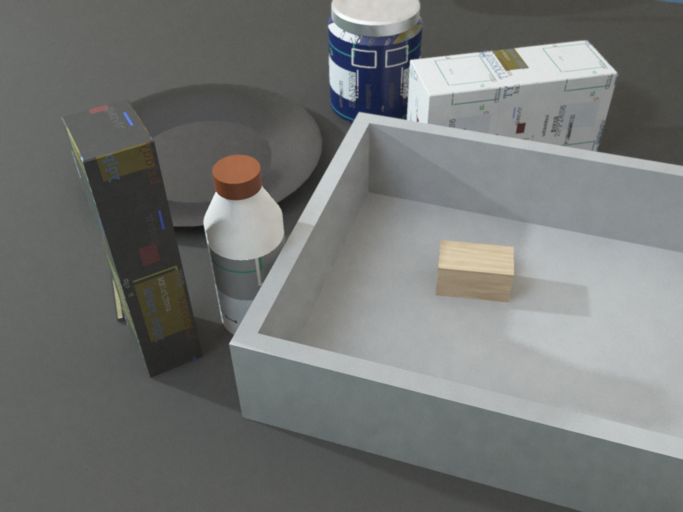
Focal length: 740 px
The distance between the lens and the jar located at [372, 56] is 67.3 cm.
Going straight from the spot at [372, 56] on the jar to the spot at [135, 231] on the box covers 32.8 cm.
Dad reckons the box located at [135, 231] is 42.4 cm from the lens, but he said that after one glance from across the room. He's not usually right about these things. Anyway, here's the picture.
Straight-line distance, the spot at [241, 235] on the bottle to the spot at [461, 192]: 22.6 cm.
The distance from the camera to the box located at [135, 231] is 43.1 cm.
